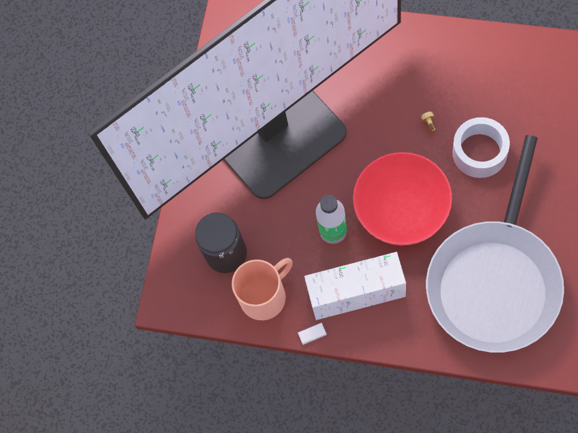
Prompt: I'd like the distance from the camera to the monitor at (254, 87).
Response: roughly 185 centimeters

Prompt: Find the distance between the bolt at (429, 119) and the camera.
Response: roughly 206 centimeters

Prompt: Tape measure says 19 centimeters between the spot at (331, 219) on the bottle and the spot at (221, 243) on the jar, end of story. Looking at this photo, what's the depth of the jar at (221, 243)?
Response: roughly 183 centimeters

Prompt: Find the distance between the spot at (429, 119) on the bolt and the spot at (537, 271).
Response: roughly 34 centimeters

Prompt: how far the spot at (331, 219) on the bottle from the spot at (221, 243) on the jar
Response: 19 centimeters

